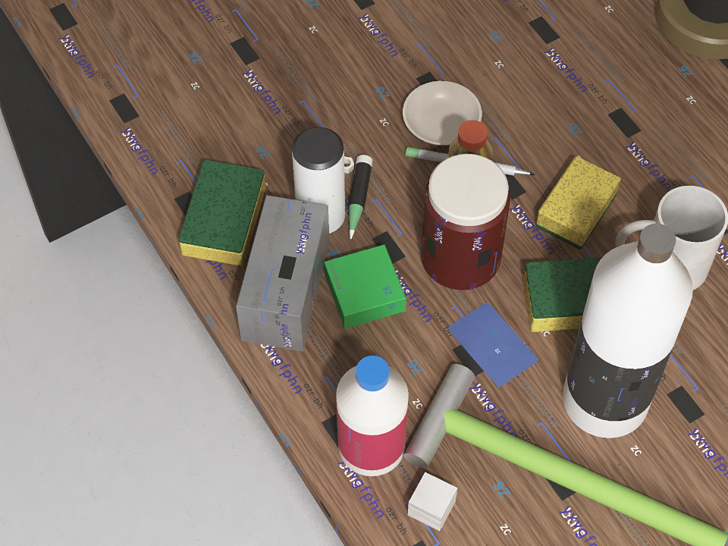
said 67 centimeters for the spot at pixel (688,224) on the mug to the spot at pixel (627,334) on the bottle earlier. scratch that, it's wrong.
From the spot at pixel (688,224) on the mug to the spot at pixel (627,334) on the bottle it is 32 centimeters.
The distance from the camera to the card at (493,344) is 155 centimeters.
